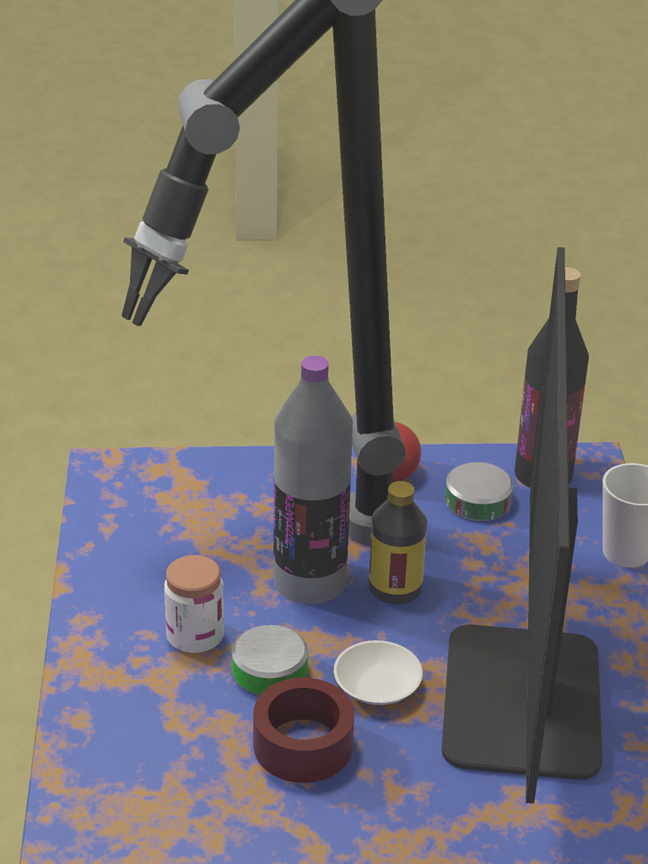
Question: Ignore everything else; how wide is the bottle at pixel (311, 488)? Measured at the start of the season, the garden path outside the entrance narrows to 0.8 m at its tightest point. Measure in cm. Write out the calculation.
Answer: Depth ≈ 192.3 cm
Endpoints: (274, 479), (350, 480)
Span in pixels = √((350 - 274)² + (480 - 479)²) = 76 px
Focal length ≈ 1700 px
Real span = depth · span in pixels / focal length = 192.3 · 76 / 1700 = 8.6 cm
